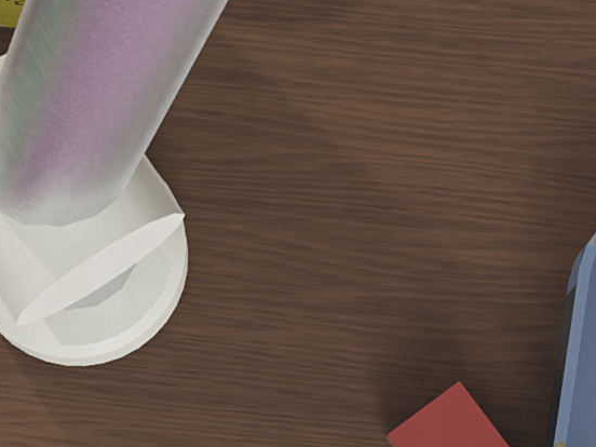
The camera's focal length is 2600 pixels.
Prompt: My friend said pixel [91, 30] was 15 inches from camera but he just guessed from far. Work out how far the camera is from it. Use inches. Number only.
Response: 25.4

